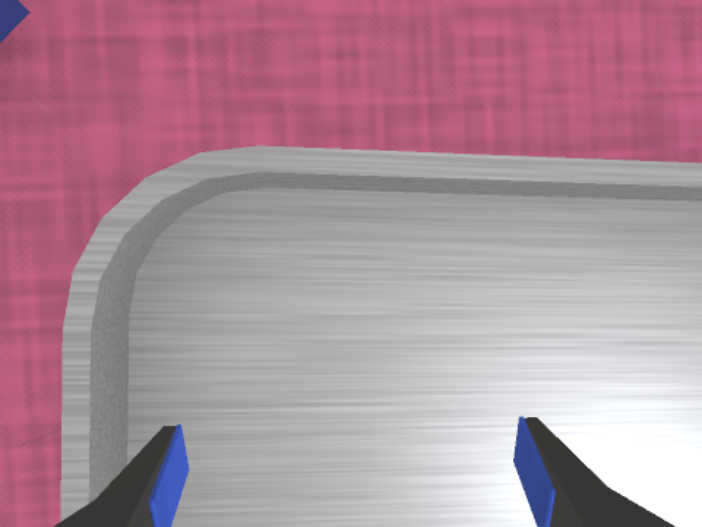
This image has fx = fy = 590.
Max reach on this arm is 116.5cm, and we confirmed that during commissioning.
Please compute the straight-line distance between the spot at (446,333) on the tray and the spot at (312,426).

6cm.

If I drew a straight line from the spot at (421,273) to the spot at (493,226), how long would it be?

3.2cm.

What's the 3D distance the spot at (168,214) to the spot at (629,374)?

17.9cm.

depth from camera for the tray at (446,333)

21.8cm.

